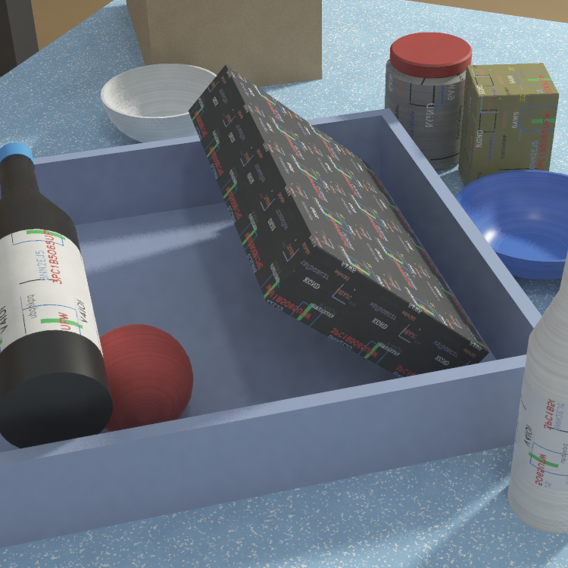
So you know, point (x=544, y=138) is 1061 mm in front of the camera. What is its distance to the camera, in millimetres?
1061
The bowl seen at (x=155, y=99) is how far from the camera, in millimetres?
1262
